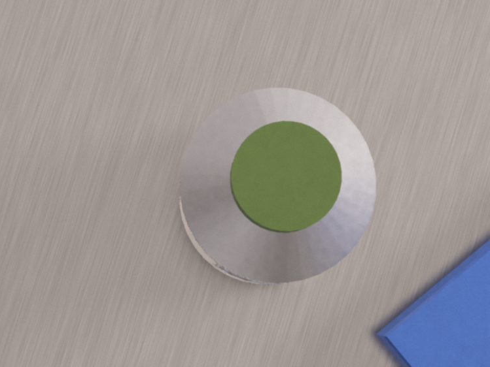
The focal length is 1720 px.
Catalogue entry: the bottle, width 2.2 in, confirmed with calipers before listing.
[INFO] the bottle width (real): 2.2 in
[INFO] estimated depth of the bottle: 17.9 in
